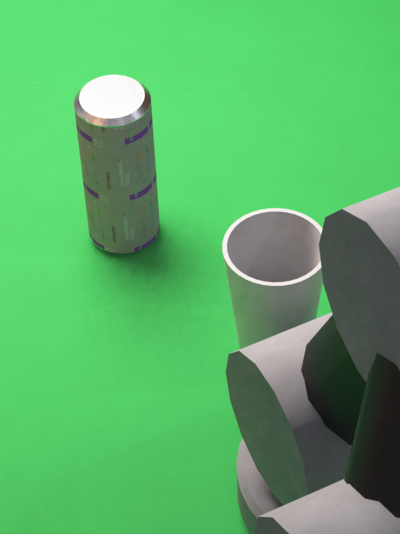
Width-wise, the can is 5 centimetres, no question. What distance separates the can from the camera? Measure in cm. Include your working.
Real size = 5.0 cm (your figure)
Opposite edges: (81, 167), (154, 161)
Apparent size = sqrt((154 - 81)^2 + (167 - 161)^2) = 73 px
Focal length: about 1600 px
Depth = focal length * real size / apparent size = 1600 * 5.0 / 73 = 109.6 cm
